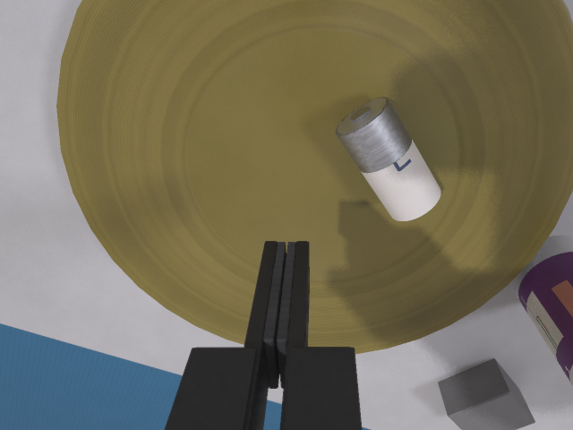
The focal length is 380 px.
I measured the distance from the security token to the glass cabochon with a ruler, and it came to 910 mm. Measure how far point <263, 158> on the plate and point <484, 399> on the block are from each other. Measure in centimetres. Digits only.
21.1
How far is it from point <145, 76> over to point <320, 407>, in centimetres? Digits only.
14.3
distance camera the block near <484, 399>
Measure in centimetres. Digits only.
23.7
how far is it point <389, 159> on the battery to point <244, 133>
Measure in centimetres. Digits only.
6.8
